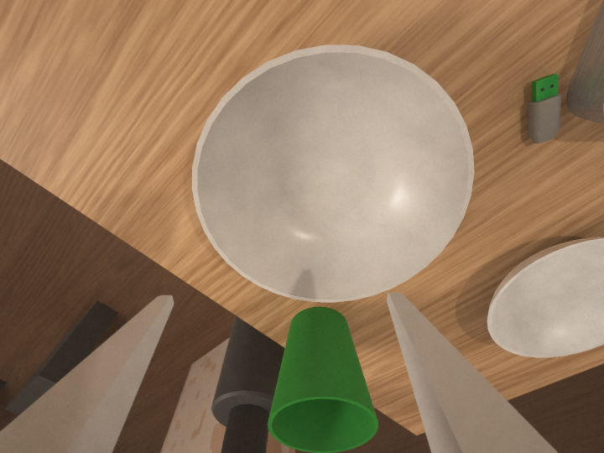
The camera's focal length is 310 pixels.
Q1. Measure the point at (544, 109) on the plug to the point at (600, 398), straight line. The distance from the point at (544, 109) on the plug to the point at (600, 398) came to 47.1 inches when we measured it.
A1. The stated value is 47.1 inches.

